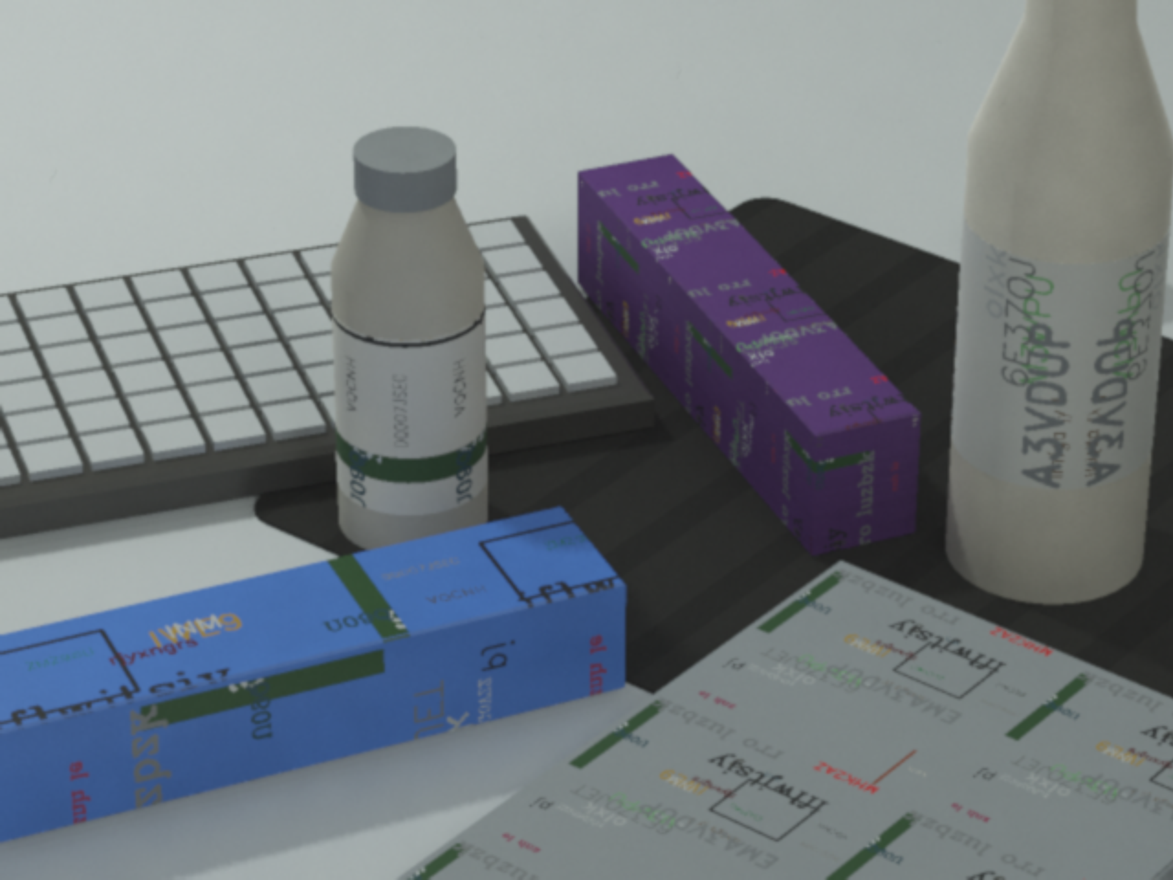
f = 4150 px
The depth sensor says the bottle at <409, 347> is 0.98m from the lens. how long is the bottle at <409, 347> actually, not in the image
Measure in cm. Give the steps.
Depth = 98.0 cm, as given
Opposite edges: (403, 127), (415, 539)
Size in the image = sqrt((415 - 403)^2 + (539 - 127)^2) = 412 px
Actual size = depth * size in the image / focal length = 98.0 * 412 / 4150 = 9.7 cm
